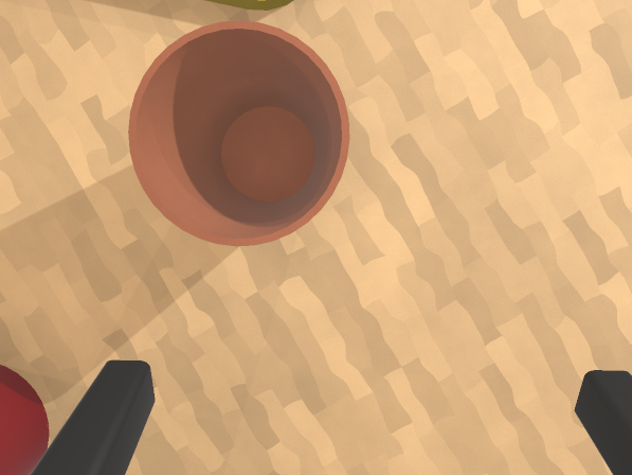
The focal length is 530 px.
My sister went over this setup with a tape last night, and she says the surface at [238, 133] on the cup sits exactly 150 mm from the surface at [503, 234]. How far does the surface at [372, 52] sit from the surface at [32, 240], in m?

0.21m

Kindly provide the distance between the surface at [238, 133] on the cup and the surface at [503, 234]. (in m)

0.15m

